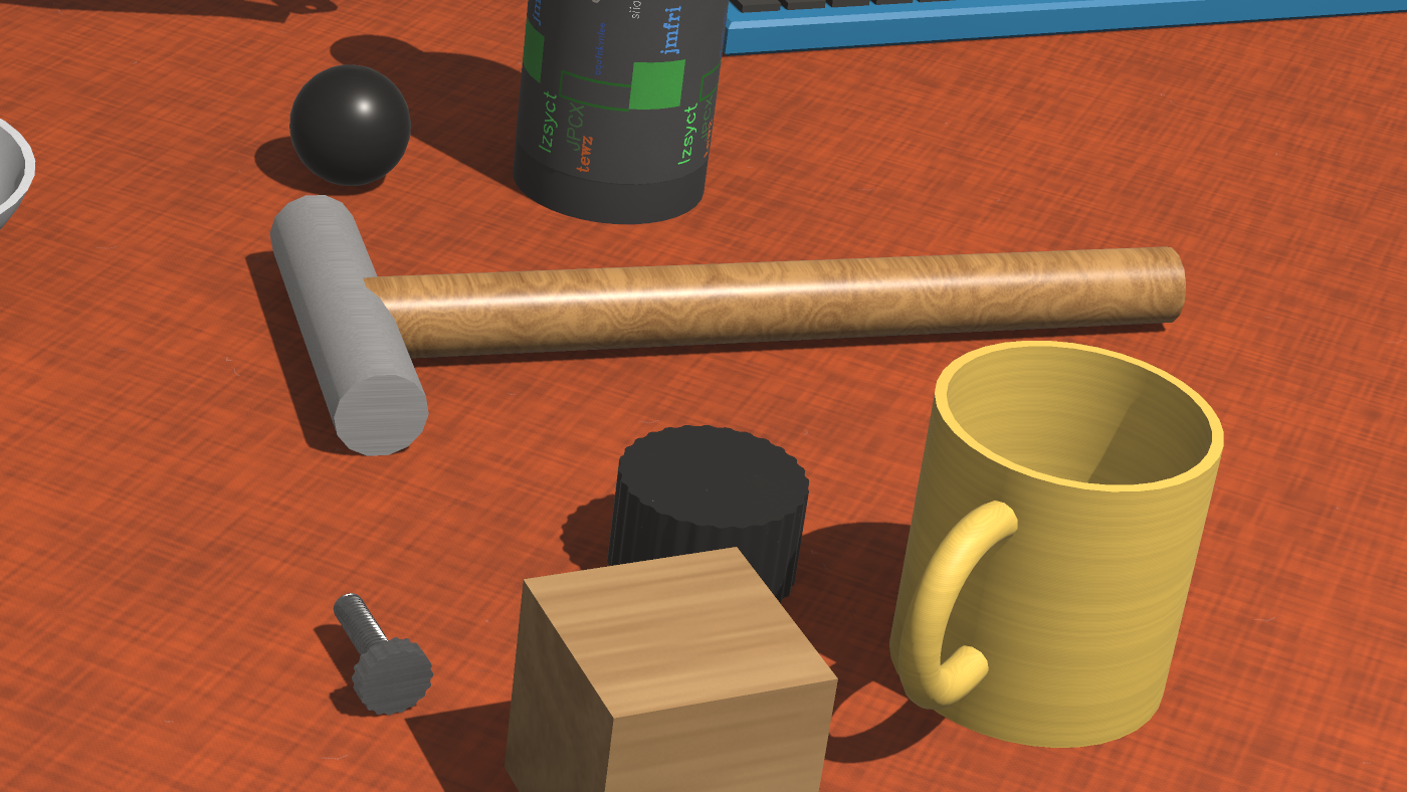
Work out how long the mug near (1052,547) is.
10.6 centimeters
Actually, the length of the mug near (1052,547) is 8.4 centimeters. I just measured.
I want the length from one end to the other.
8.4 centimeters
